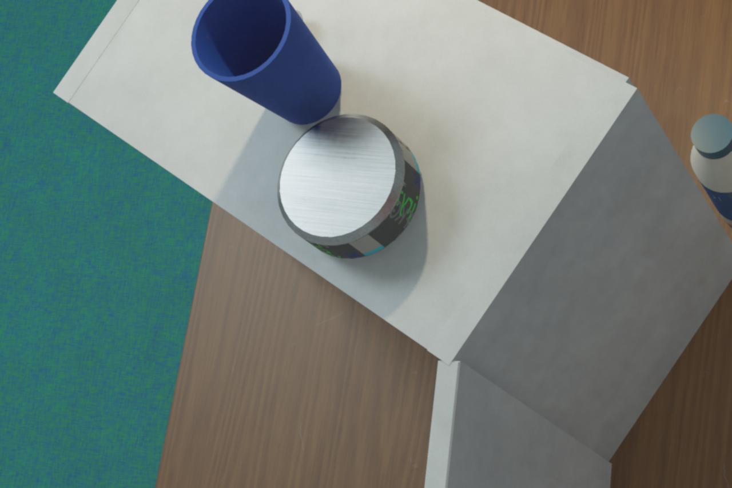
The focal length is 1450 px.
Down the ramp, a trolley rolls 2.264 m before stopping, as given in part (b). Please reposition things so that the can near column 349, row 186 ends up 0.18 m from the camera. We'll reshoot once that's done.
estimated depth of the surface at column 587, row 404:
1.041 m
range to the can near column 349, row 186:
0.868 m
